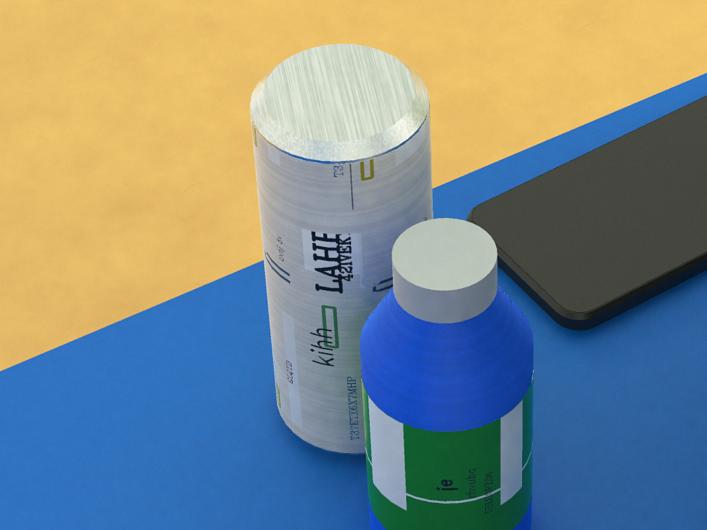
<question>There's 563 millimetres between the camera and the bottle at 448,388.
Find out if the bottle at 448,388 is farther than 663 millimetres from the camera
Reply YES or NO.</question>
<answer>NO</answer>
